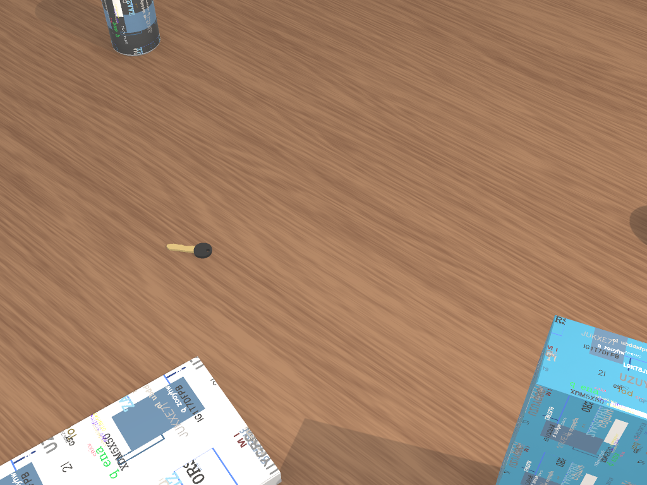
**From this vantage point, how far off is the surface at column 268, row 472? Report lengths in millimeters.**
662 mm

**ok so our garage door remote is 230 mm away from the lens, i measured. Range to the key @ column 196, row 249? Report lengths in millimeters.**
844 mm

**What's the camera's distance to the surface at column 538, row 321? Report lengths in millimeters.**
784 mm

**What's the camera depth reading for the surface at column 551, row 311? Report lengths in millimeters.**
792 mm

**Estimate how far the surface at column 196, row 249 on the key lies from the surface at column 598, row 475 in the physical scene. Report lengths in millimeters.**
471 mm

